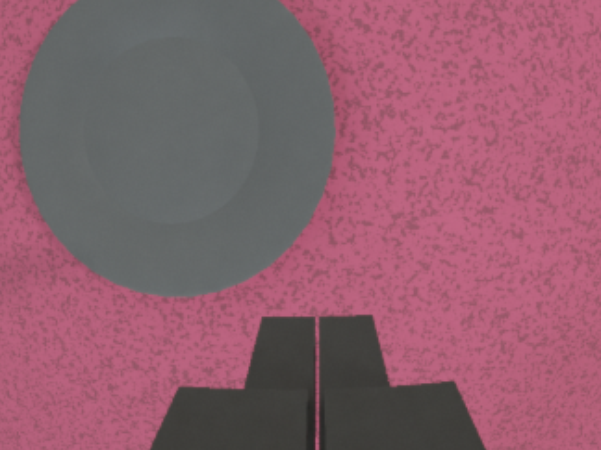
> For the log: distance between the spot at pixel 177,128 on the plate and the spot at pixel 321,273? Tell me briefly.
114 millimetres
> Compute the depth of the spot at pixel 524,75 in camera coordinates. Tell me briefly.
219 millimetres from the camera.
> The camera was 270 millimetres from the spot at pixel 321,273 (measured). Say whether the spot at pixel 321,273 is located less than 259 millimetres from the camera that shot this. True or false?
false
